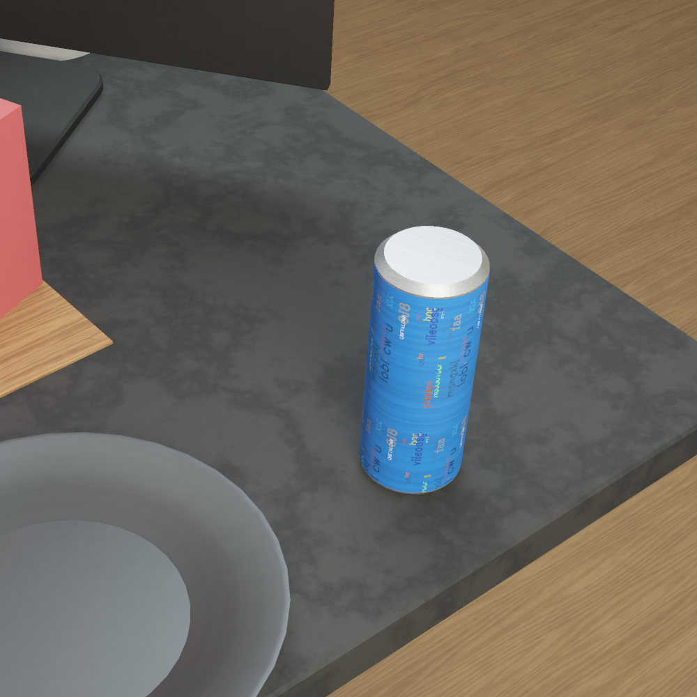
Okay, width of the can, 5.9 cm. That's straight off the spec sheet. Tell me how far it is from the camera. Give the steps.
True size ≈ 5.9 cm (from the question)
Opposite edges: (367, 355), (475, 364)
Apparent size = √((475 − 367)² + (364 − 355)²) = 108 px
Focal length ≈ 1350 px
Depth = focal length × true size / apparent size = 1350 × 5.9 / 108 = 73.8 cm
